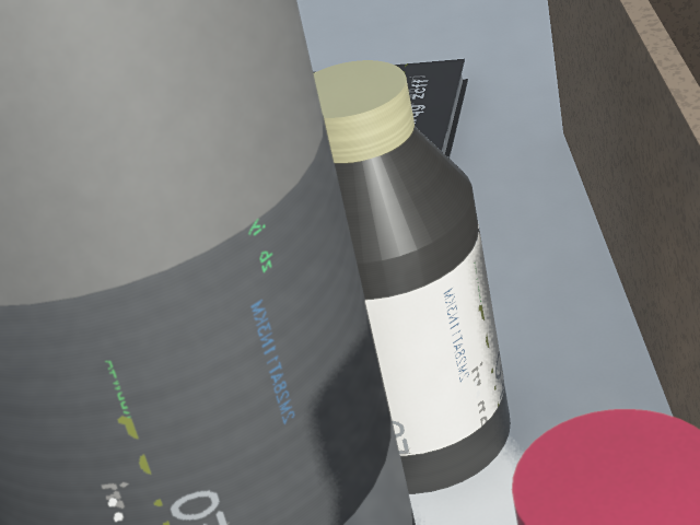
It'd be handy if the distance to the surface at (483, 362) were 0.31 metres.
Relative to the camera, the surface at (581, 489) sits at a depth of 0.2 metres.
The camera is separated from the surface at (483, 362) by 0.39 metres.
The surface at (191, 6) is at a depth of 0.22 metres.
